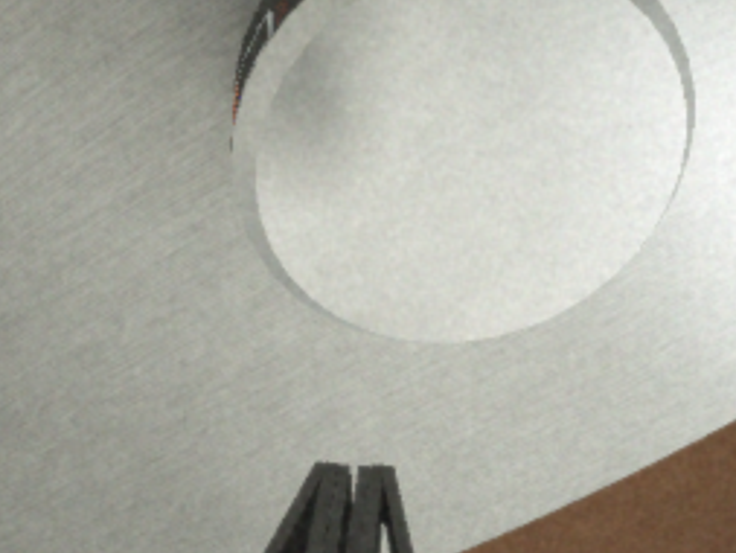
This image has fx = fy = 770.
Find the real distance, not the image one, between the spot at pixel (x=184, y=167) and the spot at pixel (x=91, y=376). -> 0.068 metres
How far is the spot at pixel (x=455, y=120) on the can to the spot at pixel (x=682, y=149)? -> 0.044 metres
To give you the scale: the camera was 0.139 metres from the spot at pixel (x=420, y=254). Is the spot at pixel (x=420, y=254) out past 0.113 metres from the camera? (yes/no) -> yes
